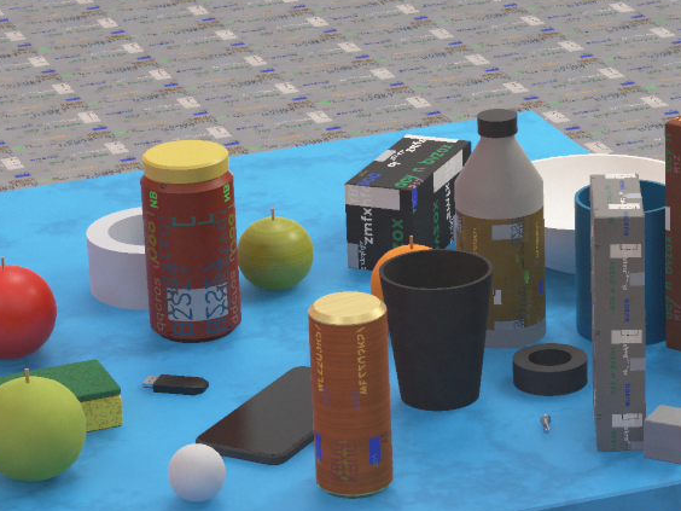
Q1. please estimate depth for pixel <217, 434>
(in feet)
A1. 7.3 feet

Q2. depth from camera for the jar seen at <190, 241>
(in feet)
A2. 7.8 feet

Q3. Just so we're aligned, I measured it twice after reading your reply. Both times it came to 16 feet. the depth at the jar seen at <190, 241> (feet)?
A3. 16 feet

